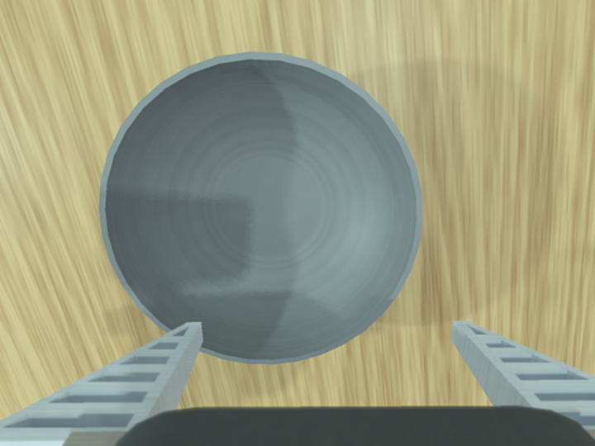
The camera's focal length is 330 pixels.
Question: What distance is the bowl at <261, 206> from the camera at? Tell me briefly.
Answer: It's roughly 20.9 cm from the lens.

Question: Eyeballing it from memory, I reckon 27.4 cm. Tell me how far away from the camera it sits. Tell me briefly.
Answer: Maybe 20.9 cm.

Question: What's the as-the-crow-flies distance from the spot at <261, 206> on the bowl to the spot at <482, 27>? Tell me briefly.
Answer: My estimate is 16.3 cm.

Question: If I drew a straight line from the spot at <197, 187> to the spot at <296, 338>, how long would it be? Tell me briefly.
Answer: Straight line: 10.8 cm.

